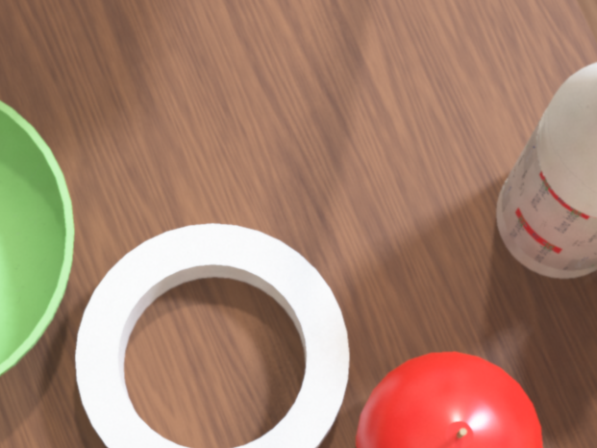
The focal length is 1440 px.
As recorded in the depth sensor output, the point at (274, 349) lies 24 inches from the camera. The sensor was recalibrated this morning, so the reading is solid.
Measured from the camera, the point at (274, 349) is 24 inches away.
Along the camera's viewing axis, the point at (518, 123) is 25 inches out.
